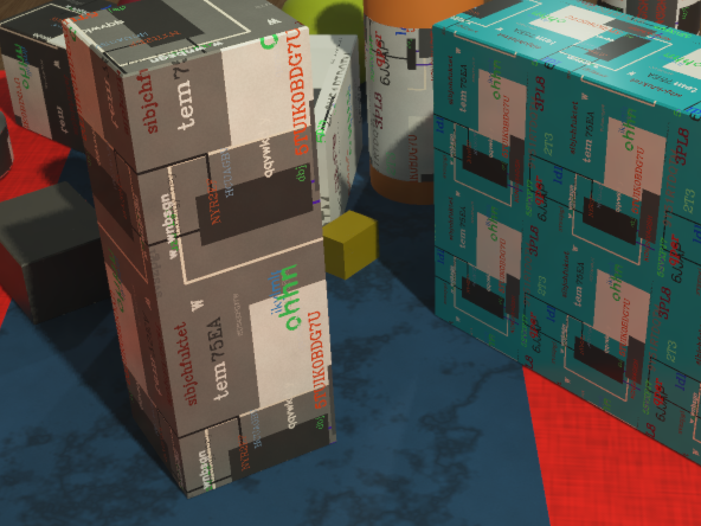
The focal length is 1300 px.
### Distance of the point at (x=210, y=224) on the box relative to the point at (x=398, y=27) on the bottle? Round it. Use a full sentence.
Going straight from the point at (x=398, y=27) on the bottle to the point at (x=210, y=224) on the box covers 25 cm.

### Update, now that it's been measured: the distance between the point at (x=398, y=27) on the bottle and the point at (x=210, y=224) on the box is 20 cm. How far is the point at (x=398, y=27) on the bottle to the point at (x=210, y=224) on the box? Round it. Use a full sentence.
Going straight from the point at (x=398, y=27) on the bottle to the point at (x=210, y=224) on the box covers 20 cm.

